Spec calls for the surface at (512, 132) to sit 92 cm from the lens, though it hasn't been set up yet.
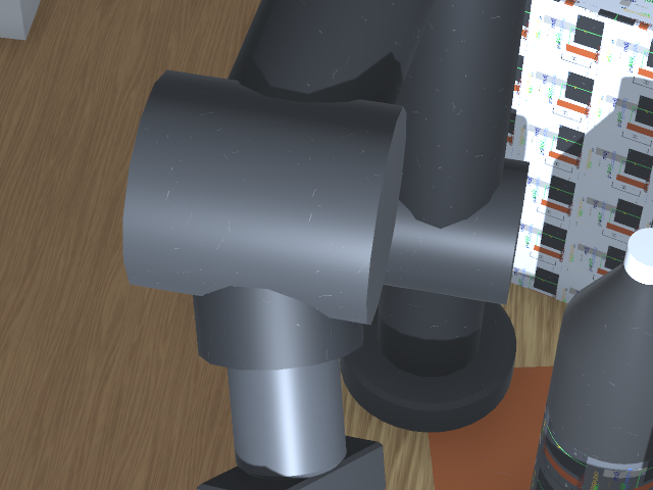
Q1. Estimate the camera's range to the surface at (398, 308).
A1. around 125 cm

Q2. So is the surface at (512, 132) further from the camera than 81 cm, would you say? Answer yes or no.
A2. yes

